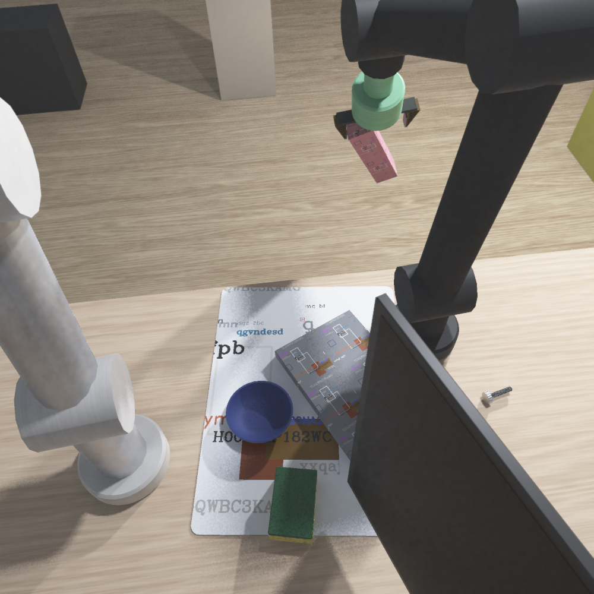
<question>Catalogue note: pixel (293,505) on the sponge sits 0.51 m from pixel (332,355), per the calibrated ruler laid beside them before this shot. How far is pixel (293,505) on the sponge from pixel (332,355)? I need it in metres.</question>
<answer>0.51</answer>
